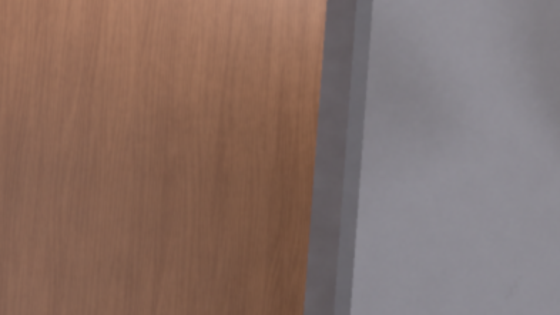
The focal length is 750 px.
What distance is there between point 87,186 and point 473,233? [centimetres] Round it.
62
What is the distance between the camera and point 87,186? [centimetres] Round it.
69
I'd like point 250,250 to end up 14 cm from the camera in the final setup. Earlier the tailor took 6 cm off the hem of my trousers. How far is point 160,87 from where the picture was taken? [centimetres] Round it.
70
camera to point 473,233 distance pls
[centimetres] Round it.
11
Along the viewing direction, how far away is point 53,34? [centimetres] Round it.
69
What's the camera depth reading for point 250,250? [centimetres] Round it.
71
